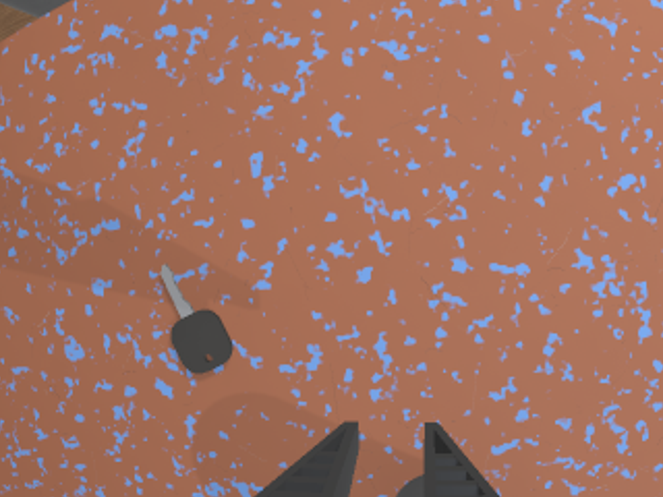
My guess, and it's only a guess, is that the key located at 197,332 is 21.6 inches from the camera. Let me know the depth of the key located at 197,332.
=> 10 inches
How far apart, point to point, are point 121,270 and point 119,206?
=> 1.2 inches
